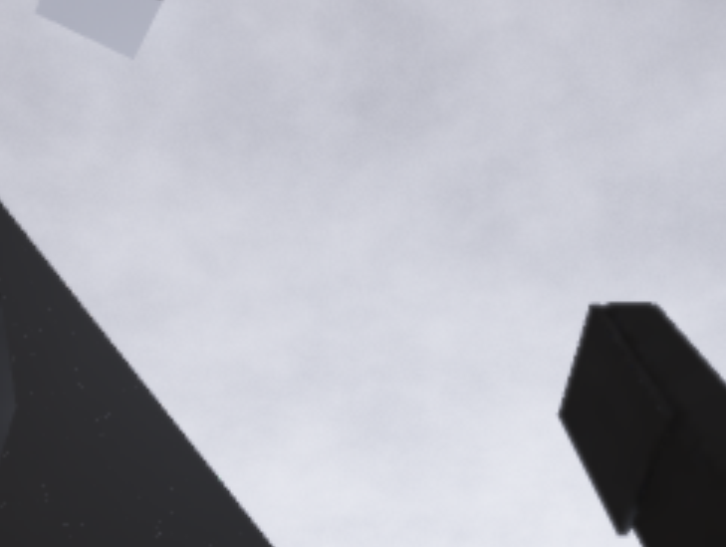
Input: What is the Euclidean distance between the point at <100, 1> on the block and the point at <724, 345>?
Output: 27.1 centimetres
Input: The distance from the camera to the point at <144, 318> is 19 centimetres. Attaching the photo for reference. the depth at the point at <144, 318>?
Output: 19 centimetres
